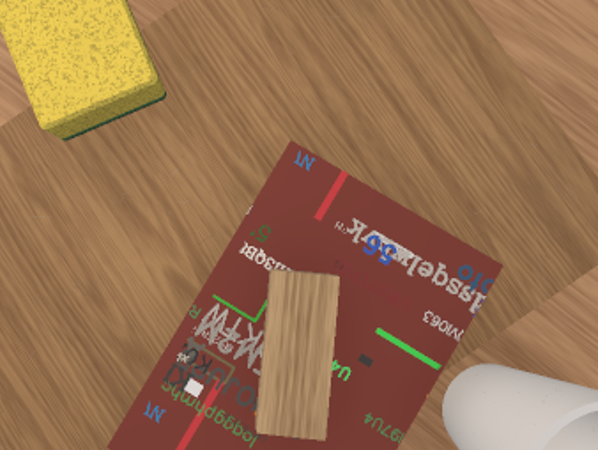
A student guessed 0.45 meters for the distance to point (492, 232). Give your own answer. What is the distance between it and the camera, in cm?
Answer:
The depth is 34.3 cm.
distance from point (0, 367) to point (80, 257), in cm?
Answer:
About 7.5 cm.
